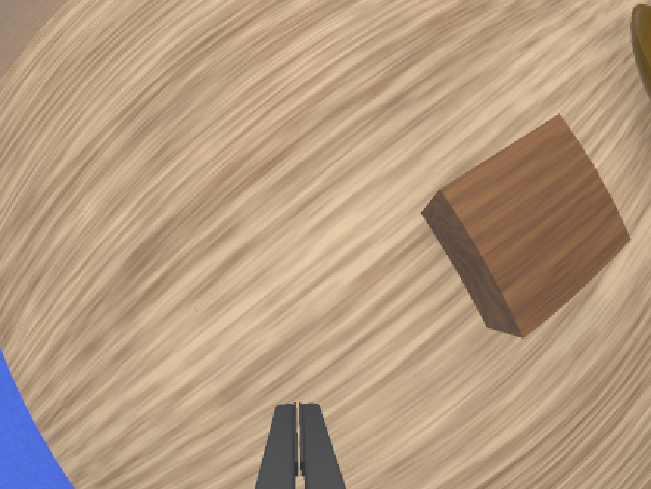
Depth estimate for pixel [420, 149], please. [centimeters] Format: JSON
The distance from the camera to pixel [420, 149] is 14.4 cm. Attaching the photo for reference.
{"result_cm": 14.4}
